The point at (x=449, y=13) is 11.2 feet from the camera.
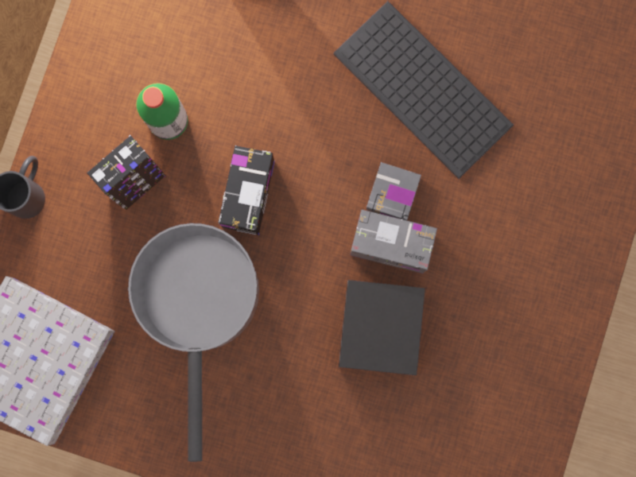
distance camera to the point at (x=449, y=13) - 11.2 feet
